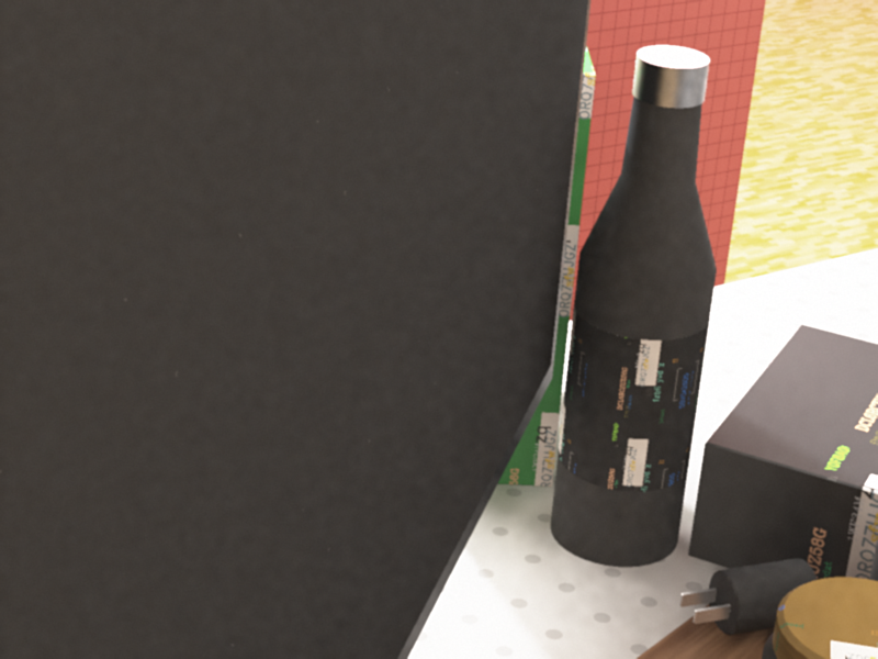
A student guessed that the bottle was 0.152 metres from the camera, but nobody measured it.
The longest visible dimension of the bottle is 0.235 metres.
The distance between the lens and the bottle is 0.784 metres.
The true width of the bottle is 0.059 metres.
